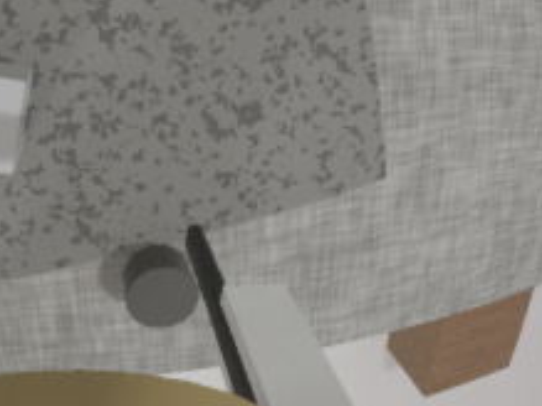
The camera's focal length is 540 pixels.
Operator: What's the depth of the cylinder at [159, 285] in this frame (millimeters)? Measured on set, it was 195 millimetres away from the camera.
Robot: 195 millimetres
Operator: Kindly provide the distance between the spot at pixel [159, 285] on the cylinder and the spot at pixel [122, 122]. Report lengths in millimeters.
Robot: 61 millimetres
